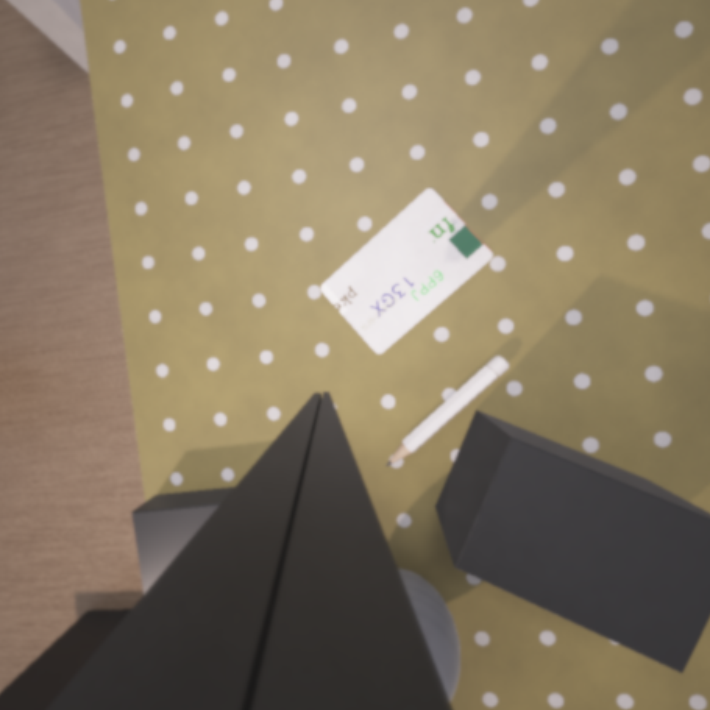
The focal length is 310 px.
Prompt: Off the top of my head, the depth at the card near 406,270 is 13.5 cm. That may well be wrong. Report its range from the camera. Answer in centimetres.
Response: 18.2 cm.

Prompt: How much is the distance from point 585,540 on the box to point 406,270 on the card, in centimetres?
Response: 14.7 cm.

